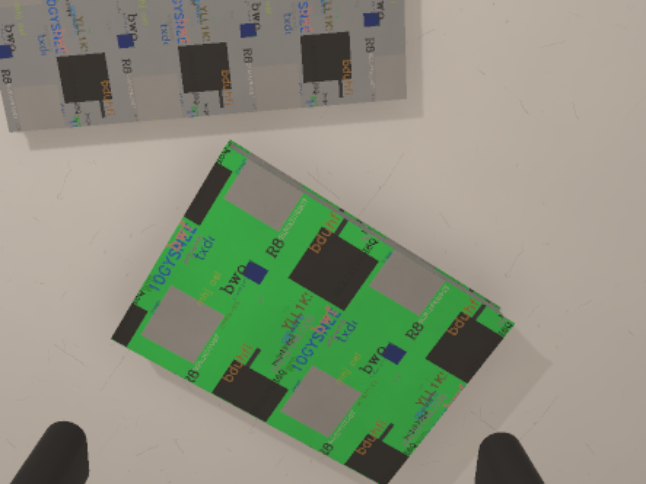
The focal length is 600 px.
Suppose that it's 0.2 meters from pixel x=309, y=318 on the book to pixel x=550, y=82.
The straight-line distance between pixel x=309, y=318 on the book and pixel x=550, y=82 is 0.2 meters.
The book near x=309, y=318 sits 0.37 meters from the camera.
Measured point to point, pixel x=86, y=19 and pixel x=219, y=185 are 0.117 meters apart.
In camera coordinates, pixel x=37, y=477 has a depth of 0.122 meters.
